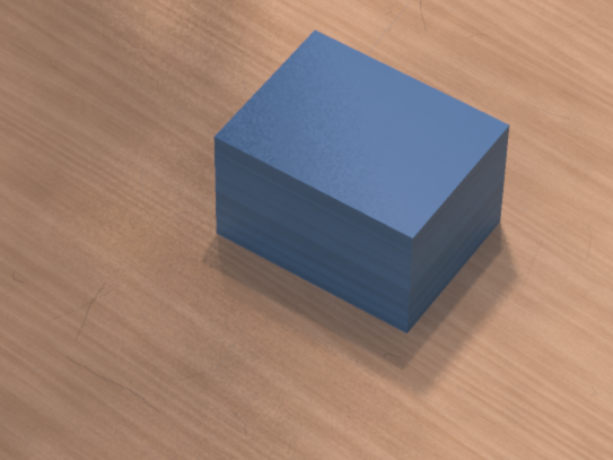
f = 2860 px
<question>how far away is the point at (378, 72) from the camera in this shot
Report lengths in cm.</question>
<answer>70 cm.</answer>
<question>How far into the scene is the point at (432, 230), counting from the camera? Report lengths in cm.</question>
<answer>67.5 cm.</answer>
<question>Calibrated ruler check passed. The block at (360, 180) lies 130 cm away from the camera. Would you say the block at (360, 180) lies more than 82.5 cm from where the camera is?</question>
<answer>Yes.</answer>
